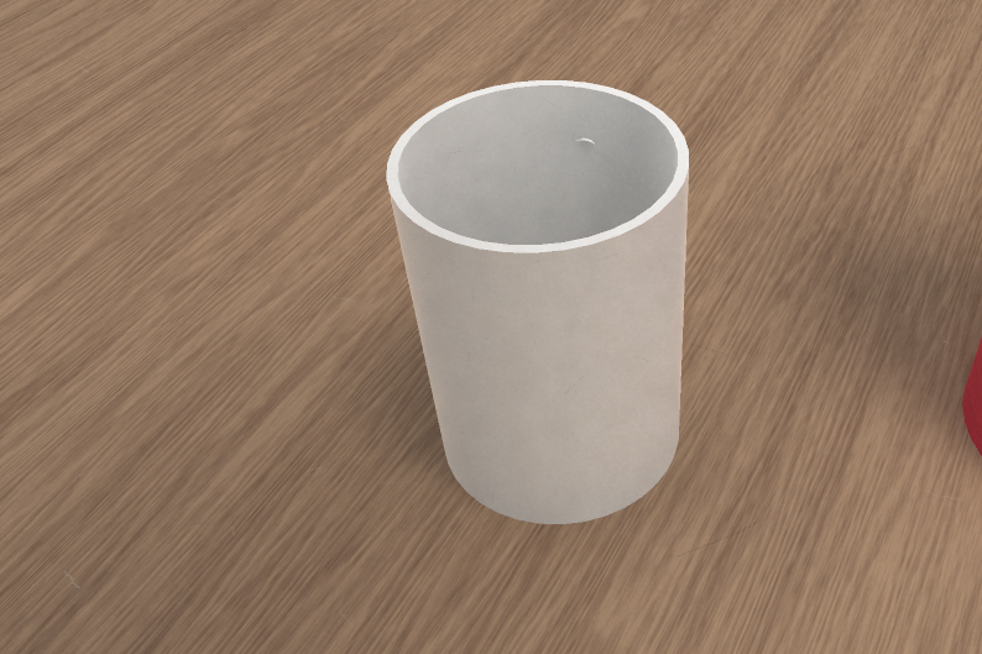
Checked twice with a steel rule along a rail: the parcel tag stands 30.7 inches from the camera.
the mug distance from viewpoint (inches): 10.3
